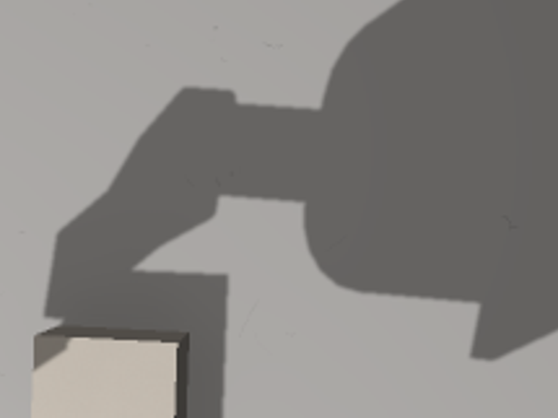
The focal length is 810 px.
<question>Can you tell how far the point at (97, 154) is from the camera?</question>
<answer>Its depth is about 191 mm.</answer>
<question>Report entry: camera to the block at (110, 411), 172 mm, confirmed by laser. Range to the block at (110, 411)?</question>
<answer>I'll go with the given 172 mm.</answer>
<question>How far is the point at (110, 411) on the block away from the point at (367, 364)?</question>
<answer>I get 59 mm.</answer>
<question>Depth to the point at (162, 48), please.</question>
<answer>The camera is 191 mm from the point at (162, 48).</answer>
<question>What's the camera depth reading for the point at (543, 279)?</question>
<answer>It's 186 mm away.</answer>
